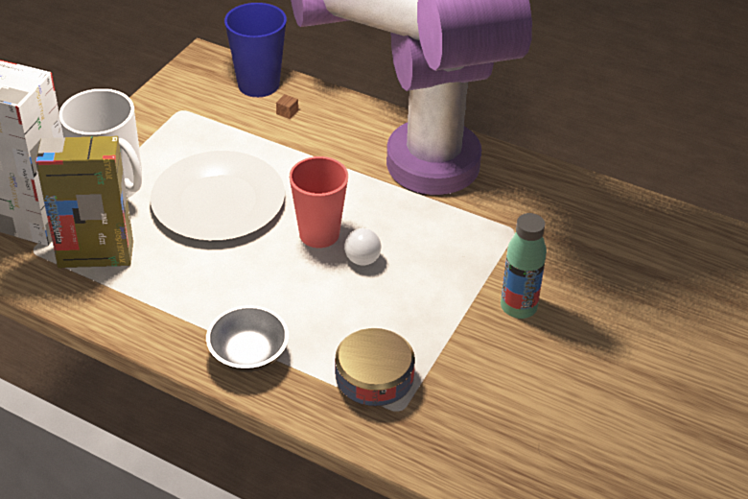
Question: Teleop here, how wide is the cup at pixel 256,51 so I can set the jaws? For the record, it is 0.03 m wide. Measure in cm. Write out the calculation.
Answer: Actual size ≈ 3.0 cm (your figure)
Answer: 3.0 cm
